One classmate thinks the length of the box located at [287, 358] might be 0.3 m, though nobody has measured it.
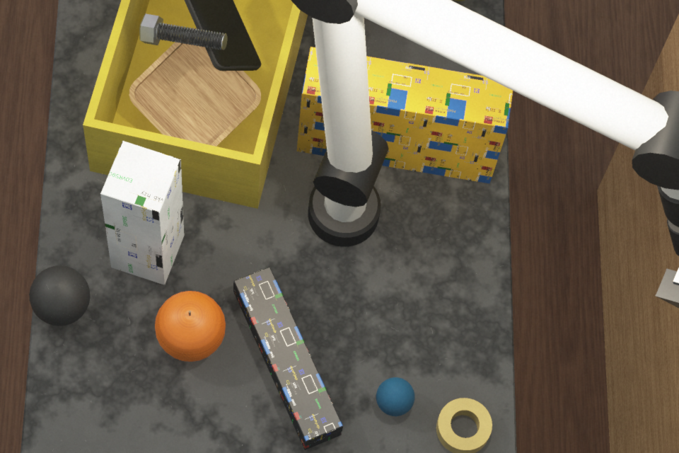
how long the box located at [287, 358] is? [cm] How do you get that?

Distance from the camera ≈ 200.8 cm
Opposite edges: (250, 274), (325, 441)
Size in pixels = √((325 − 250)² + (441 − 274)²) = 183 px
Focal length ≈ 1820 px
Real size = distance from the camera × size in pixels / focal length = 200.8 × 183 / 1820 = 20.2 cm
